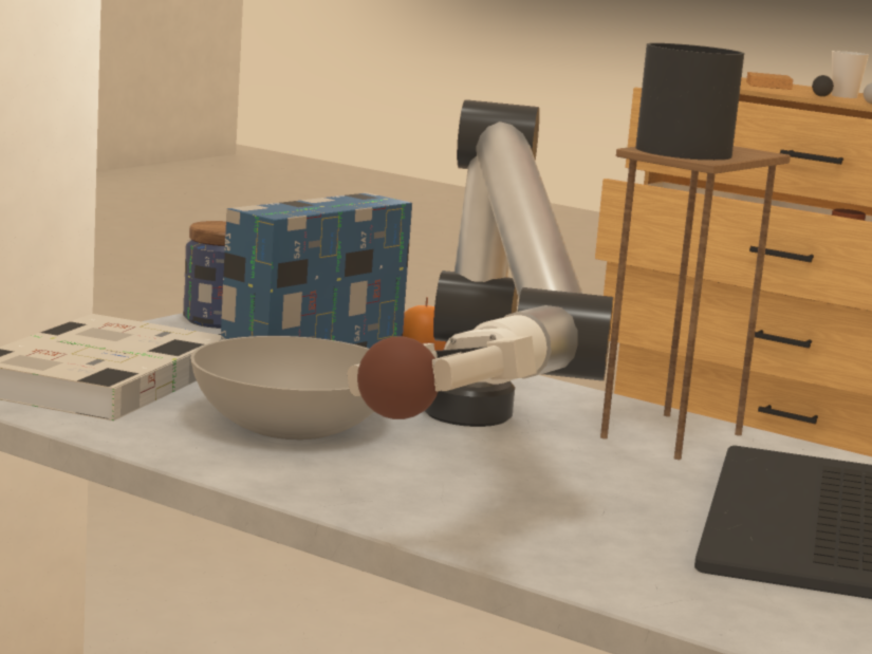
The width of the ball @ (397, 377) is 51 mm.
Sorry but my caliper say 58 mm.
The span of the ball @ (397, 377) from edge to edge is 58 mm.
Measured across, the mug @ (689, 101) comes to 99 mm.
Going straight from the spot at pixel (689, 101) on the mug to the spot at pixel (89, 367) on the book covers 691 mm.
